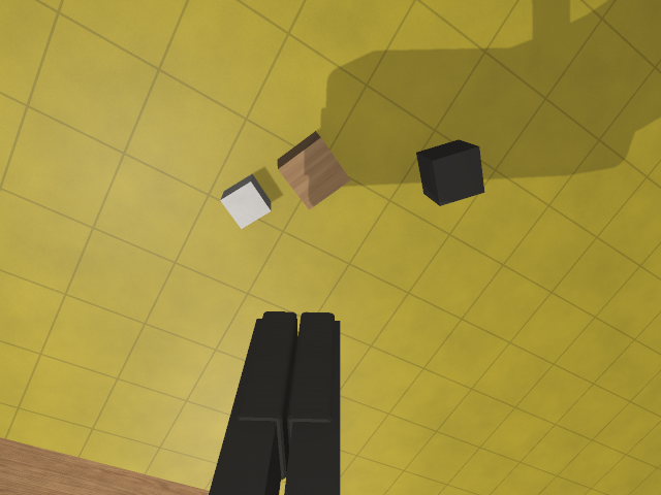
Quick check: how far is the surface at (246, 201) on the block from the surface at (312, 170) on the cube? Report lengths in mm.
43 mm

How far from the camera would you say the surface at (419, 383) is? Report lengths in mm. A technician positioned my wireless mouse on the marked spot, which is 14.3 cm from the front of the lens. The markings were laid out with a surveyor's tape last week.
332 mm or so.

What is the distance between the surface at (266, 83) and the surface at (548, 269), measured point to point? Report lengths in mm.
roughly 241 mm

